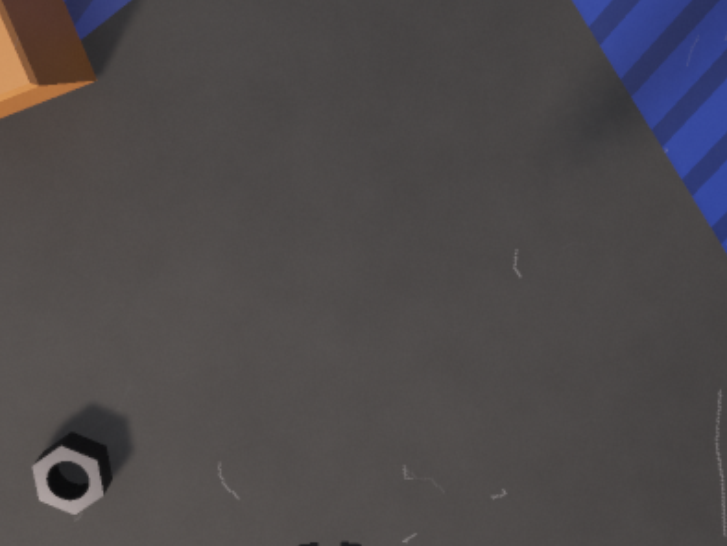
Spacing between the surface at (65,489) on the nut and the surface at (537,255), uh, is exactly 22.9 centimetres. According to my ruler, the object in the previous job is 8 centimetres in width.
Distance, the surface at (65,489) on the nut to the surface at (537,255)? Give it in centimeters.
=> 22.9 centimetres
